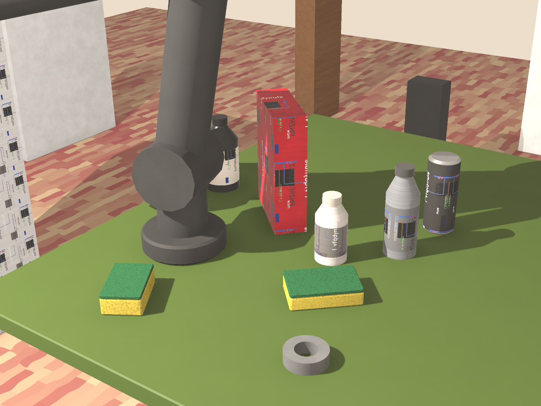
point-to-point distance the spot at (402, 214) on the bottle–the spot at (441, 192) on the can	11.2 centimeters
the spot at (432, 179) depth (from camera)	126.1 centimeters
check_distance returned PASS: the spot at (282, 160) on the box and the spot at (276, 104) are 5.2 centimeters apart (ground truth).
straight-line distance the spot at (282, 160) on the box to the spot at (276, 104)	5.2 centimeters
